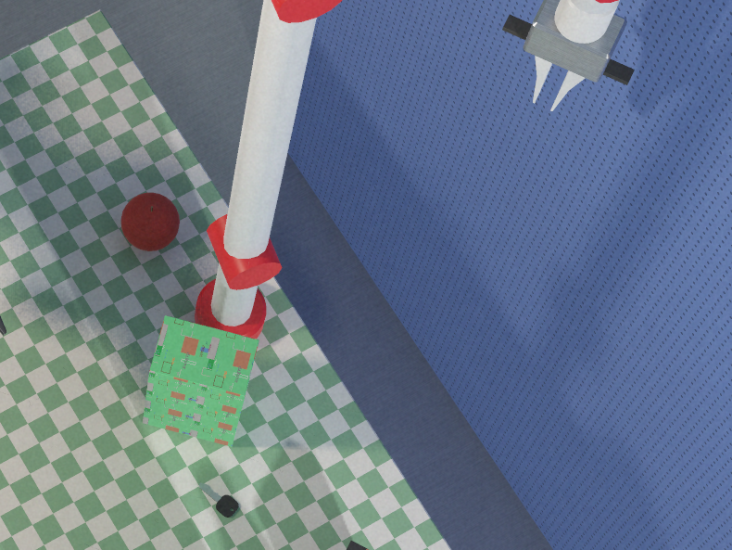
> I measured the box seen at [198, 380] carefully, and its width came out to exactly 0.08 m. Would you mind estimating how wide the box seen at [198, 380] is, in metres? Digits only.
0.08
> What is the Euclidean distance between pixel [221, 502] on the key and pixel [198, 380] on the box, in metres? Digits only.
0.15
